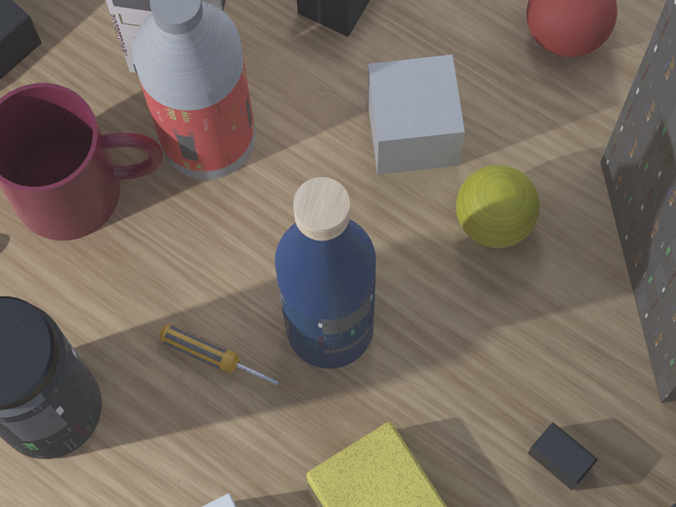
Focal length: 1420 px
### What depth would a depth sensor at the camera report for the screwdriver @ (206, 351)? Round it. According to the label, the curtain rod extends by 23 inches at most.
37 inches

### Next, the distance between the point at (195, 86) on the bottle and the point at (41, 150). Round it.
7 inches

